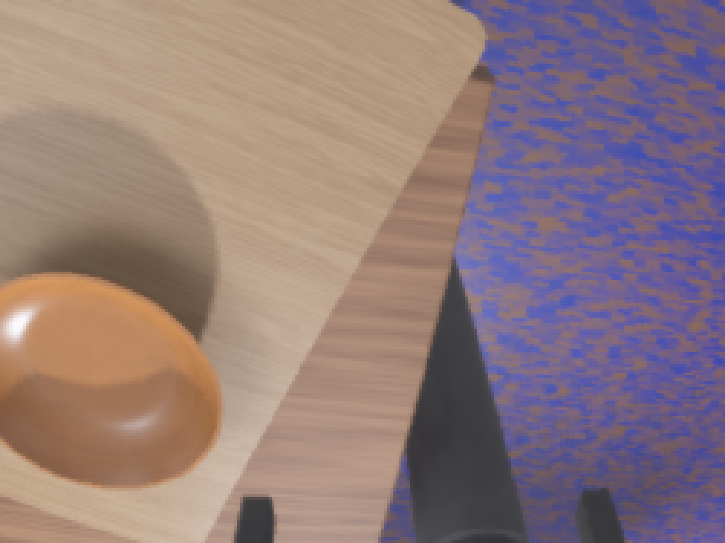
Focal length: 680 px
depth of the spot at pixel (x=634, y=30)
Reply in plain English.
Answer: The camera is 101.9 centimeters from the spot at pixel (x=634, y=30).
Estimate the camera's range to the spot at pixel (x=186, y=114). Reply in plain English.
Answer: About 32 centimeters.
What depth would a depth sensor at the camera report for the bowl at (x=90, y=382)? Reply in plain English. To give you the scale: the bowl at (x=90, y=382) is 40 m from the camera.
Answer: I think there's been a mix-up: it looks like 40 centimeters, not 40 m.
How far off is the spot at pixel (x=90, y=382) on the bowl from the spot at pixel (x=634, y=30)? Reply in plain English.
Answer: Around 98.8 centimeters.
